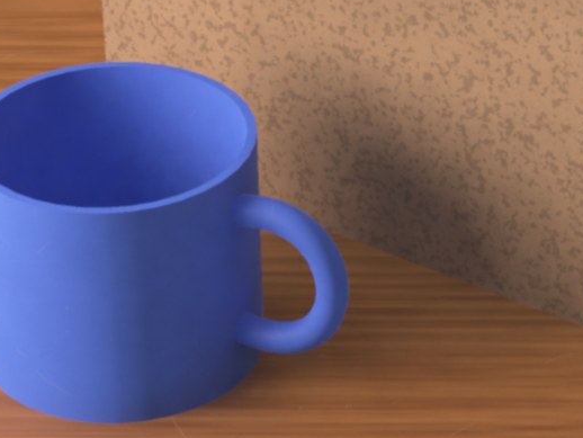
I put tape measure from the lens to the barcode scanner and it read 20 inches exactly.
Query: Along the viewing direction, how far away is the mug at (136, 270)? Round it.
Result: 37 inches
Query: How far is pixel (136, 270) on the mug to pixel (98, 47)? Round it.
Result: 10 inches
